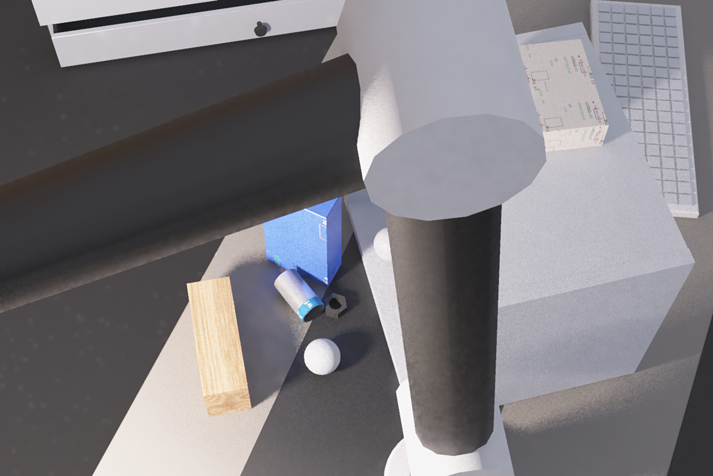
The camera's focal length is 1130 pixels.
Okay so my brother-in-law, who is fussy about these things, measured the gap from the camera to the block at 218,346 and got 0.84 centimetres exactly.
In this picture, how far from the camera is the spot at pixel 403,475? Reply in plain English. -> 124.7 centimetres.
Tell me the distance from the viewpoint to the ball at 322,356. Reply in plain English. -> Looks like 131.2 centimetres.
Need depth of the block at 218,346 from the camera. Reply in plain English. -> About 129.6 centimetres, going by the photo. Is 0.84 centimetres a typo?
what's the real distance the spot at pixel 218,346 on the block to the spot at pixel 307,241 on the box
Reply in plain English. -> Estimated: 16.1 centimetres.
